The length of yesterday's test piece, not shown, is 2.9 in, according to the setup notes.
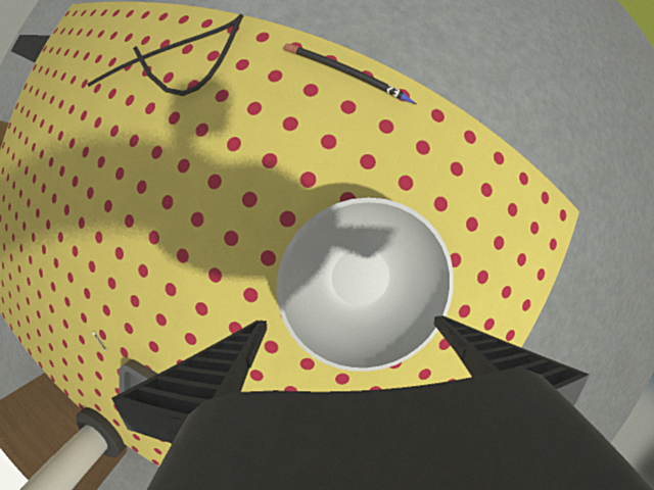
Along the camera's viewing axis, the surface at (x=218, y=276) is 8.9 in out.
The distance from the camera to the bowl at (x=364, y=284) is 8.8 in.
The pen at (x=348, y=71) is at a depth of 8 in.
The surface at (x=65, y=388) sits 9.5 in from the camera.
